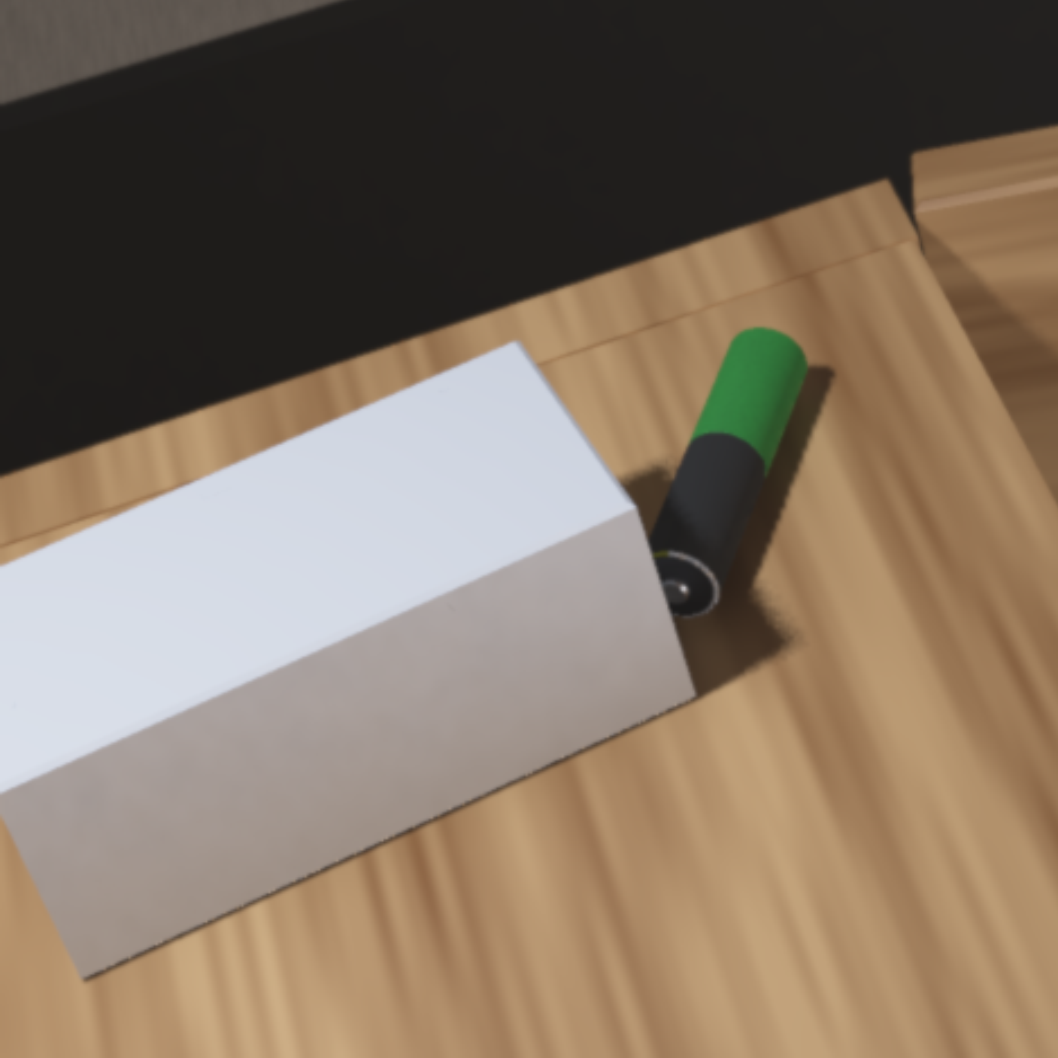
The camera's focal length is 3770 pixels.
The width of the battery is 1 cm.
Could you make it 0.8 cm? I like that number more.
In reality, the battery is 1 cm wide.
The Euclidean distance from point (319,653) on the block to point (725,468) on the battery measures 6.5 cm.
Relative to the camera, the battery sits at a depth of 46 cm.
